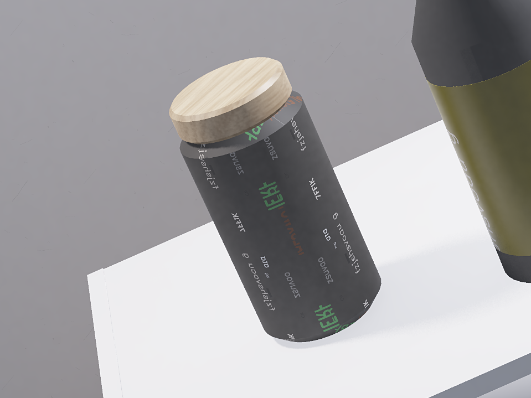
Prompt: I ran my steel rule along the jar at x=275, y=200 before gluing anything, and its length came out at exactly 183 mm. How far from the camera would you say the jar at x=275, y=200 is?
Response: 1267 mm

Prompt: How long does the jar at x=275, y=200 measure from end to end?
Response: 183 mm

